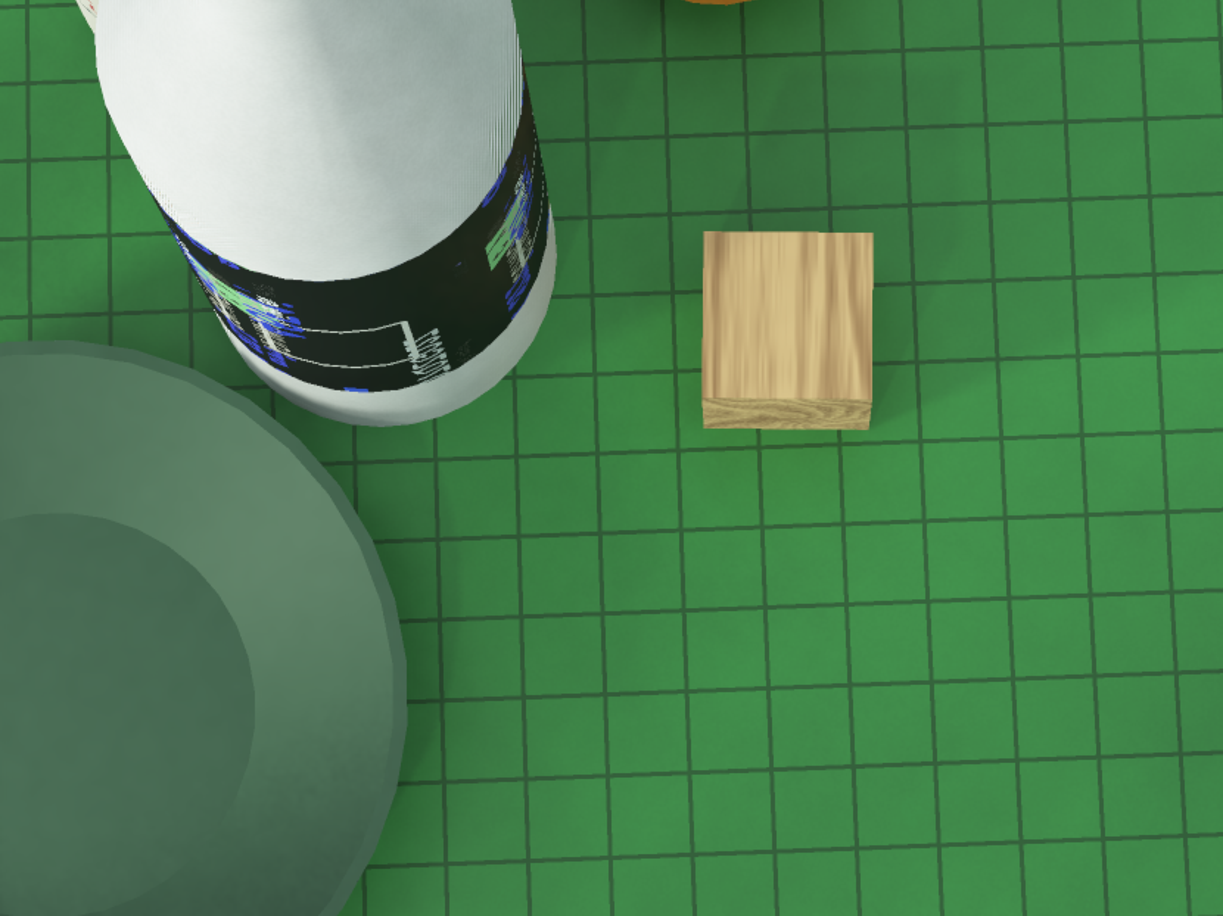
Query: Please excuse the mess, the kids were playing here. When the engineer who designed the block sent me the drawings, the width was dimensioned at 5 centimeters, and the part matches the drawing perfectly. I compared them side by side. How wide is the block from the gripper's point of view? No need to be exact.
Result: 5 centimeters
